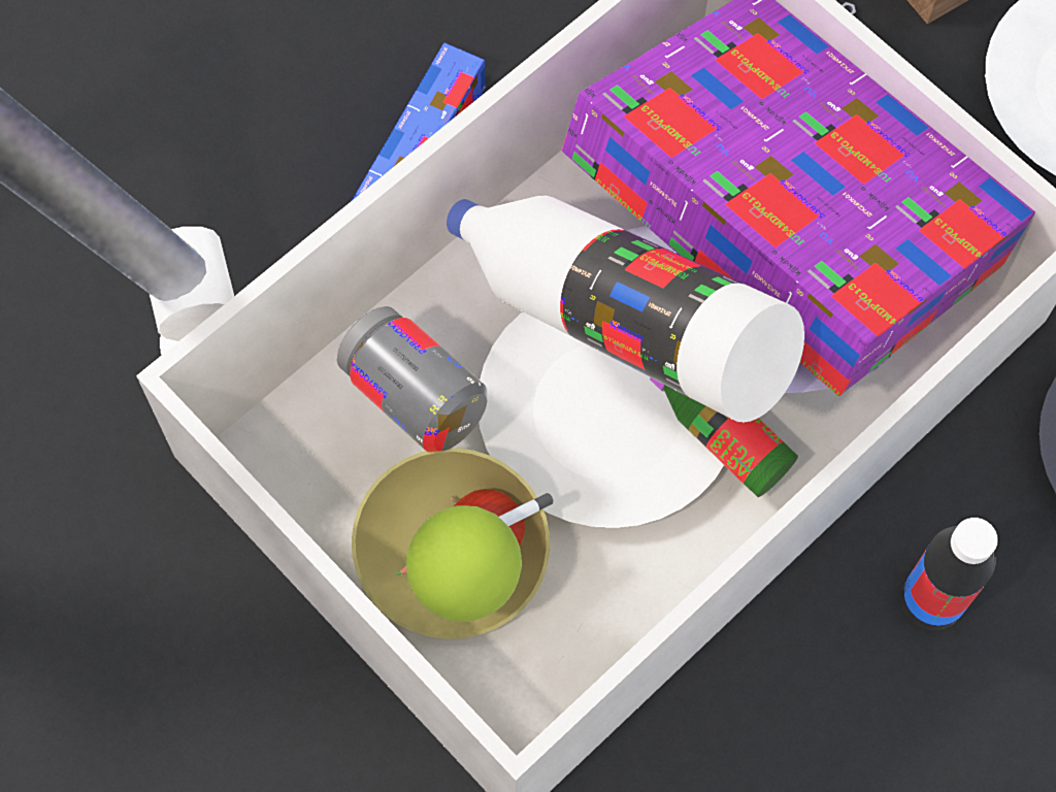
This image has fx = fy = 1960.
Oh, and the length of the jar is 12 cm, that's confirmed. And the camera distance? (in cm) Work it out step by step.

True size ≈ 12.0 cm (as stated)
Edges: (351, 326), (470, 431)
Size in the image = sqrt((470 - 351)^2 + (431 - 326)^2) = 159 px
Depth = focal length * true size / size in the image = 1960 * 12.0 / 159 = 147.9 cm
